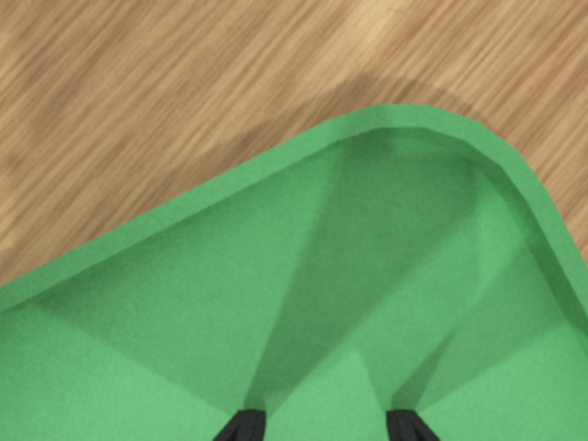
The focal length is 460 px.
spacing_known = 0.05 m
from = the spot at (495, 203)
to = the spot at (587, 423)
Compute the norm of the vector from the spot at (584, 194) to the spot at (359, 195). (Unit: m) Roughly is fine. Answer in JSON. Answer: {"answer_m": 0.05}
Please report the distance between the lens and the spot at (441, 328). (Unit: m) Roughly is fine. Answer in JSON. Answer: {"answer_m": 0.1}
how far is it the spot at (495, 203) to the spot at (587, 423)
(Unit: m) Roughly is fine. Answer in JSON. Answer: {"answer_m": 0.05}
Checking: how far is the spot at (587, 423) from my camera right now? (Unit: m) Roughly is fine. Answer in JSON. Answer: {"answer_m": 0.09}
